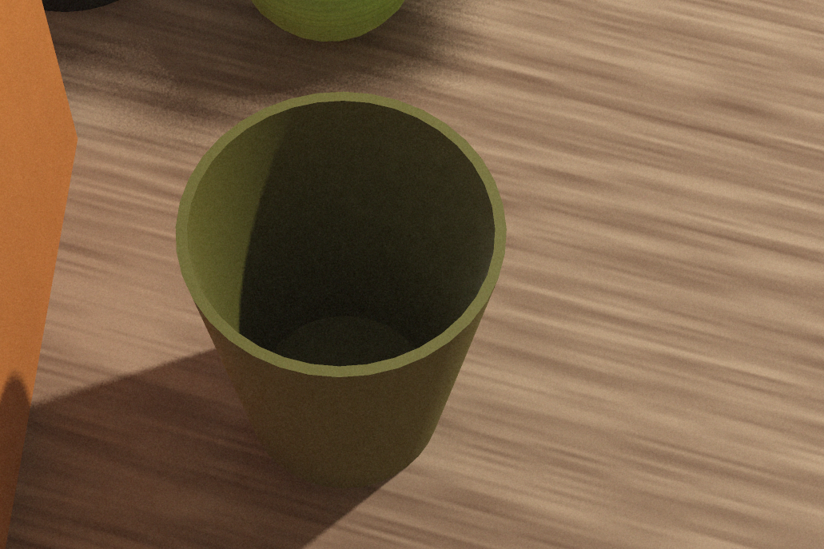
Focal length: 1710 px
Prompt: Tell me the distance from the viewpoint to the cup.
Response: Depth: 530 millimeters.

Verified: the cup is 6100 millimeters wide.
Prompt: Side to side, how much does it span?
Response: It looks closer to 83 millimeters, so I'd double-check that 6100 millimeters.

